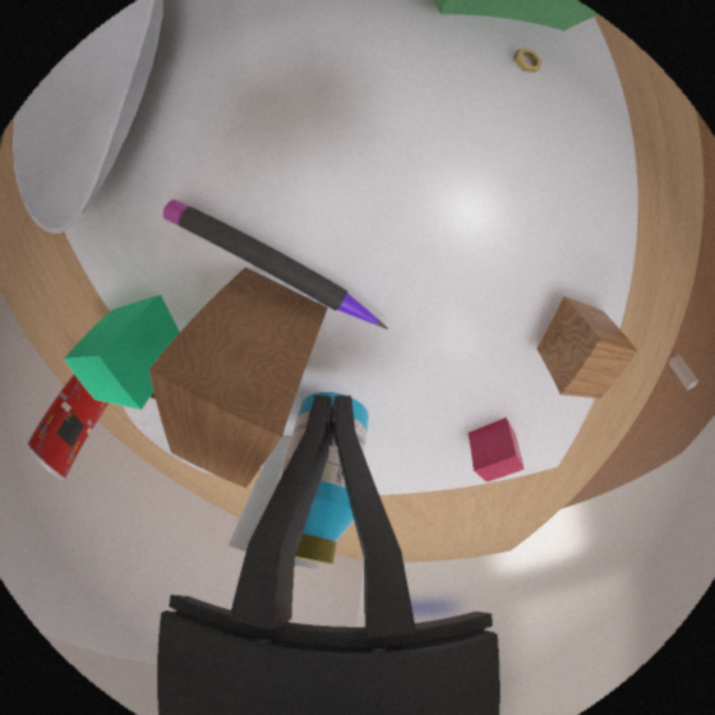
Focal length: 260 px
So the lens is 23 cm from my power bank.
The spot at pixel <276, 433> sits 7.2 cm from the camera.
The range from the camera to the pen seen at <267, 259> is 9.9 cm.
